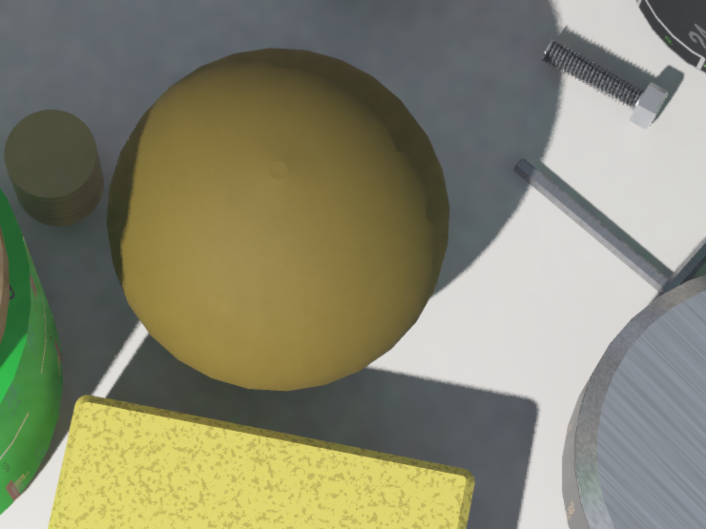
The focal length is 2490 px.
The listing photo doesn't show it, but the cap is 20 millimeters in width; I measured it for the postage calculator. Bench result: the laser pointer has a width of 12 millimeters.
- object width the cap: 20 millimeters
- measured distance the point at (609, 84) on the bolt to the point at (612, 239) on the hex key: 36 millimeters
